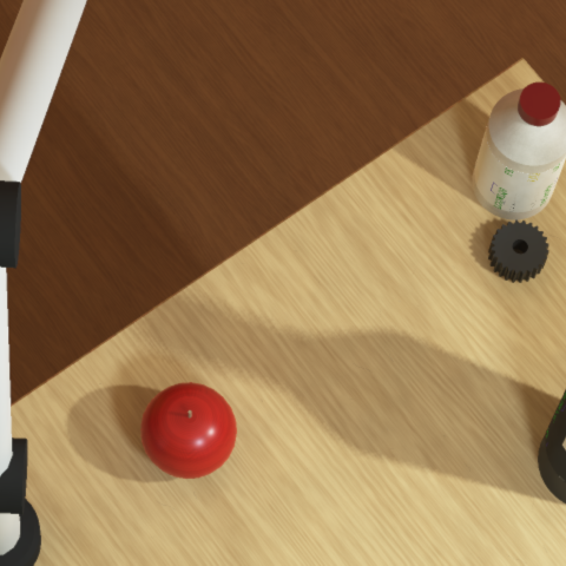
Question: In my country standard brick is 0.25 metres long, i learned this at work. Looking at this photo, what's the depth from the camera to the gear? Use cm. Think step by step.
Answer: True size ≈ 4.4 cm
Edges: (491, 242), (545, 260)
Size in the image = √((545 − 491)² + (260 − 242)²) = 57 px
Focal length ≈ 2650 px
Distance from the camera = focal length × true size / size in the image = 2650 × 4.4 / 57 = 204.6 cm
